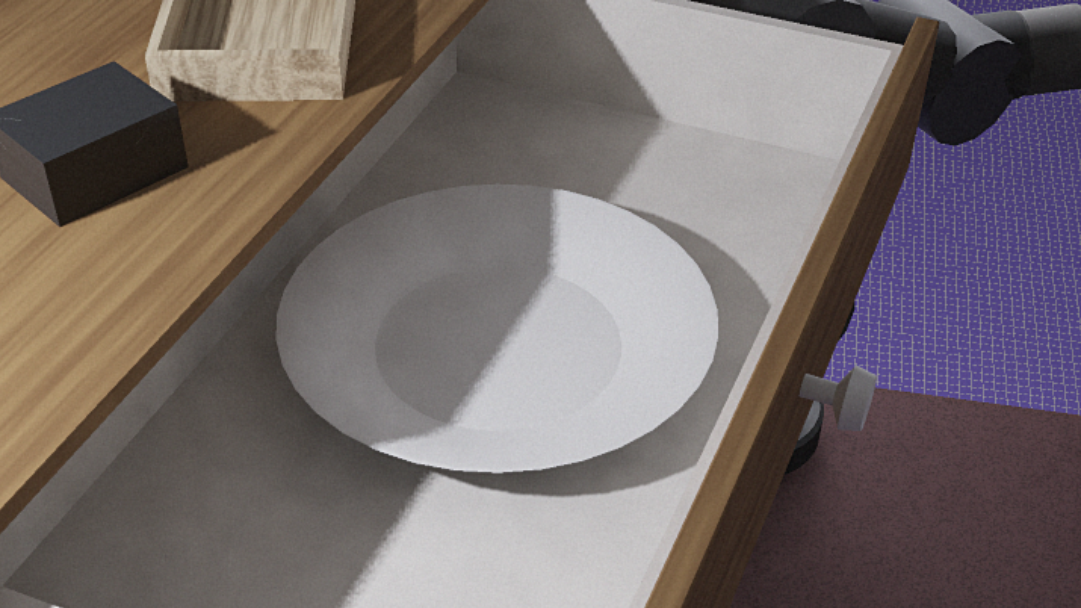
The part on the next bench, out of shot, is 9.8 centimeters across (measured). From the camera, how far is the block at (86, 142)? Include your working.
Physical size: about 7.9 cm
Opposite edges: (2, 178), (176, 107)
Size in pixels = sqrt((176 - 2)^2 + (178 - 107)^2) = 188 px
Focal length: about 1470 px
Distance = focal length * physical size / size in pixels = 1470 * 7.9 / 188 = 61.8 cm
